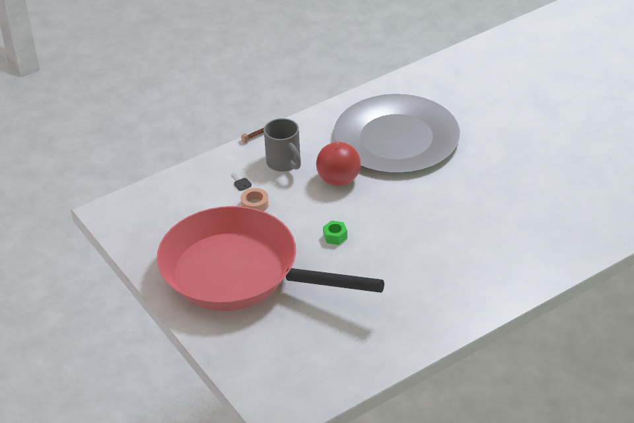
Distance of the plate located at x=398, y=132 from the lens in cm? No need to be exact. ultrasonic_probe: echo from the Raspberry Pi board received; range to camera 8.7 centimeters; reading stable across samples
260
